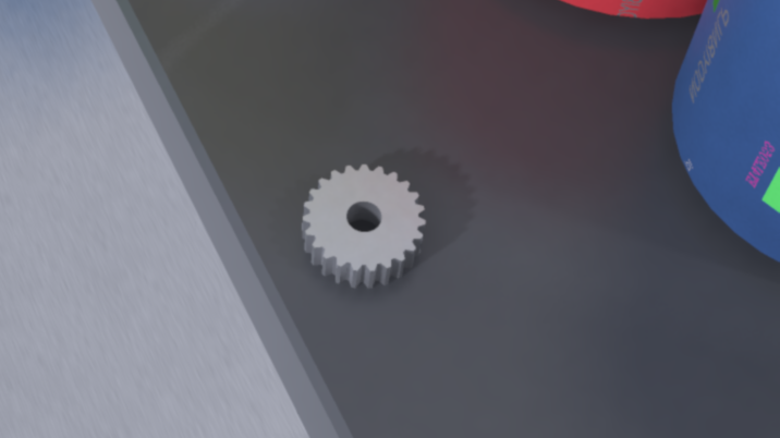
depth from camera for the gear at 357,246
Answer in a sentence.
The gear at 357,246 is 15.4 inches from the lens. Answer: The camera is 15.4 inches from the gear at 357,246.
